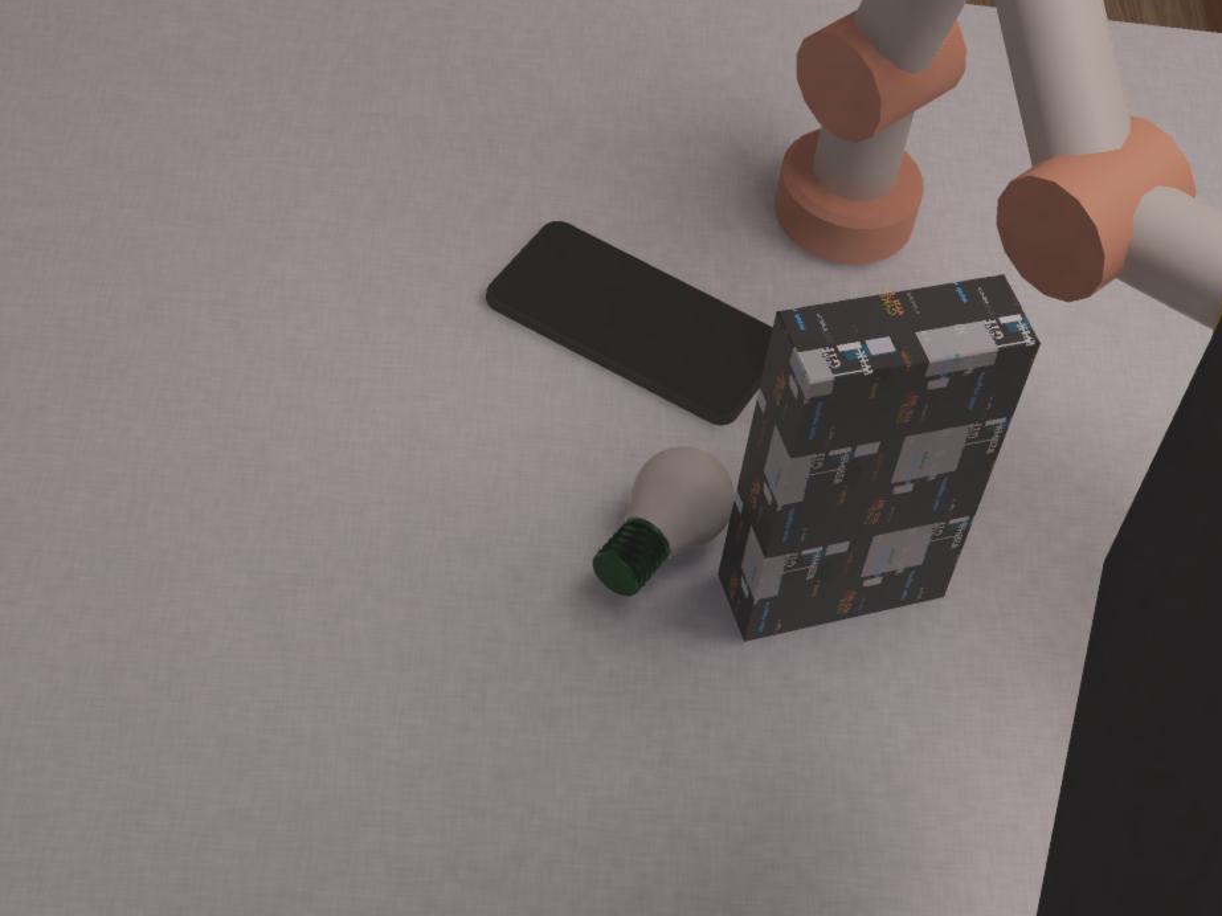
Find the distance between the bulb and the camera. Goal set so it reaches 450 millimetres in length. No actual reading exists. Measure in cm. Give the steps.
Physical size ≈ 7.5 cm
Edges: (591, 562), (725, 468)
Apparent size = √((725 - 591)² + (562 - 468)²) = 164 px
Focal length ≈ 2020 px
Distance = focal length · physical size / apparent size = 2020 · 7.5 / 164 = 92.4 cm
